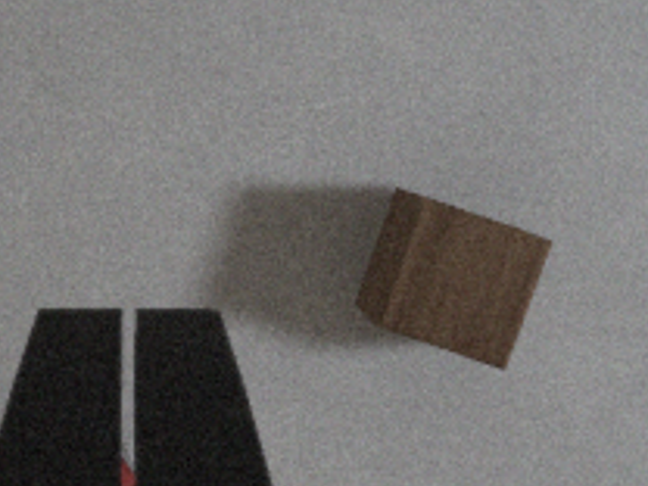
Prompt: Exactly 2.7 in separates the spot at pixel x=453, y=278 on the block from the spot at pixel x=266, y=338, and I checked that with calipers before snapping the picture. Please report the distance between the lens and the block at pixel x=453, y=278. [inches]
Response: 13.5 in.

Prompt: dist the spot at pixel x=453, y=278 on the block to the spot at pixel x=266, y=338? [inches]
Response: 2.7 in.

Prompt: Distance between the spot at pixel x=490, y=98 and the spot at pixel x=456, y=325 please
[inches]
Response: 3.1 in.

